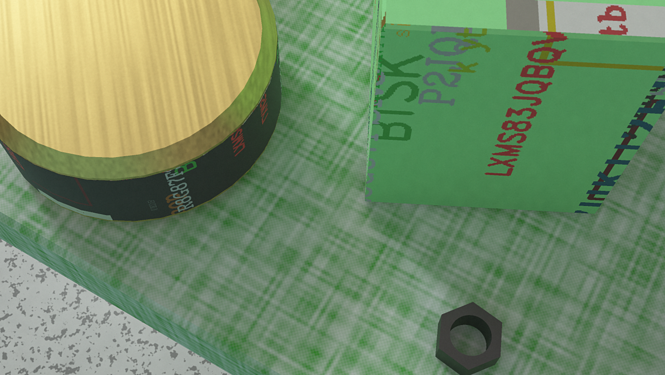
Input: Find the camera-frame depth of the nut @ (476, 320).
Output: 23 centimetres
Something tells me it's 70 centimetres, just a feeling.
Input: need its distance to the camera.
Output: 23 centimetres
